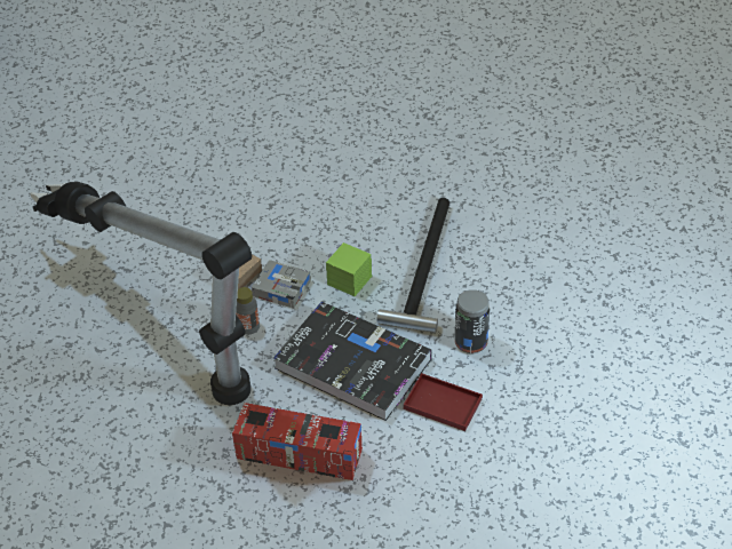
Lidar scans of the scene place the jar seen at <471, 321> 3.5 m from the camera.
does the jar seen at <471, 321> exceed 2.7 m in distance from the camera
Yes

